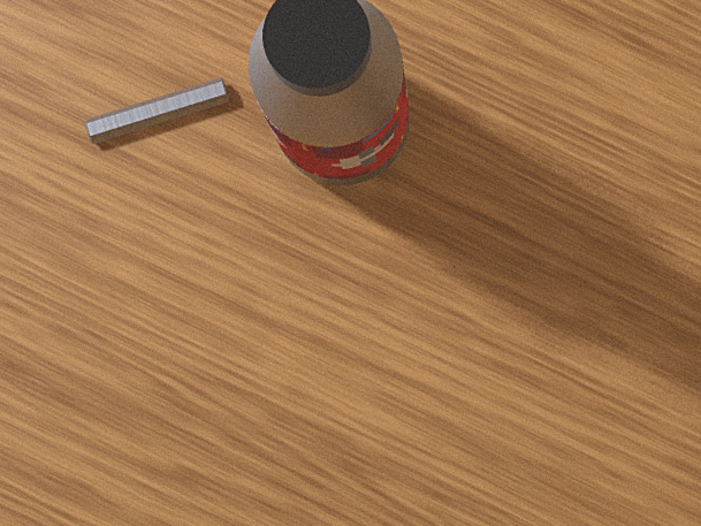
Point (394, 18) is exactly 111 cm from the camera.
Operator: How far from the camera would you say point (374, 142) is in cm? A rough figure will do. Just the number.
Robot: 101
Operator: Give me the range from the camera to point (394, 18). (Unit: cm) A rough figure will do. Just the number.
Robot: 111
